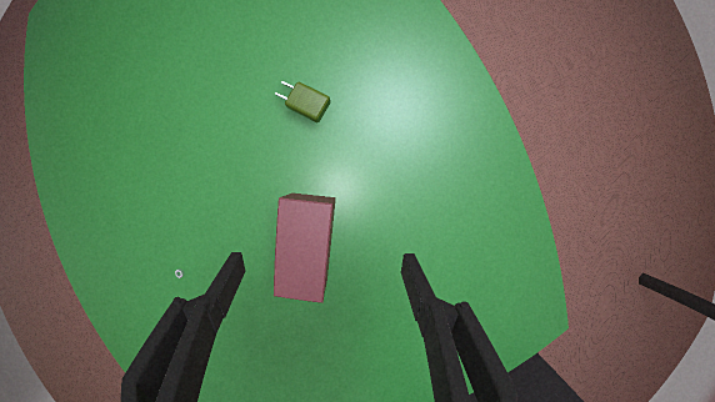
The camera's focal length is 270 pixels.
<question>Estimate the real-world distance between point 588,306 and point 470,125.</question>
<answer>~167.9 cm</answer>
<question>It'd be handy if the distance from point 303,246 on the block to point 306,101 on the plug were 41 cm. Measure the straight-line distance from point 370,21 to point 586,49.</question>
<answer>161.8 cm</answer>
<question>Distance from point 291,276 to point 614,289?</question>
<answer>Around 199.6 cm, point to point.</answer>
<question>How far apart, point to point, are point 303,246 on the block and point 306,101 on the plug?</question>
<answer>About 12.9 cm.</answer>
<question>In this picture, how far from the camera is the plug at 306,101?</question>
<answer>It's about 23.5 cm away.</answer>
